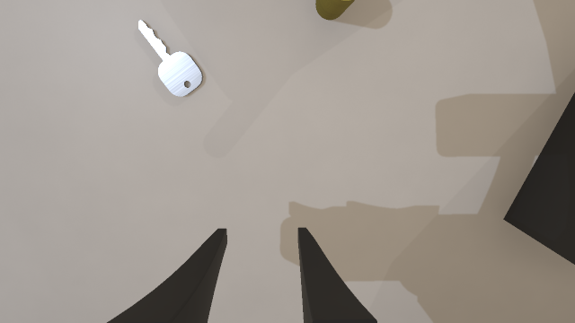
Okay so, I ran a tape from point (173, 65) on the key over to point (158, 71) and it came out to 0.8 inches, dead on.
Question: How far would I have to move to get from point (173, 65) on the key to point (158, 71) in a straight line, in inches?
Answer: 0.8

